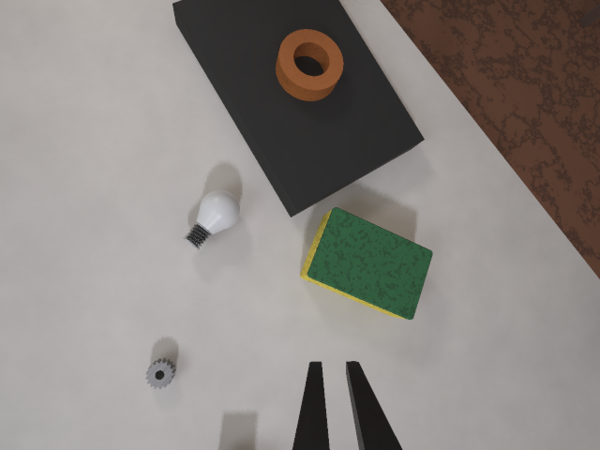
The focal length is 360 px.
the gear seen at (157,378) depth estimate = 10.7 inches.
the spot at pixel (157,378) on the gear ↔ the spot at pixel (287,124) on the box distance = 9.1 inches.
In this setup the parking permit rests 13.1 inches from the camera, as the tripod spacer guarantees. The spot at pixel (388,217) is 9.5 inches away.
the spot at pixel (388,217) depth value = 9.5 inches.
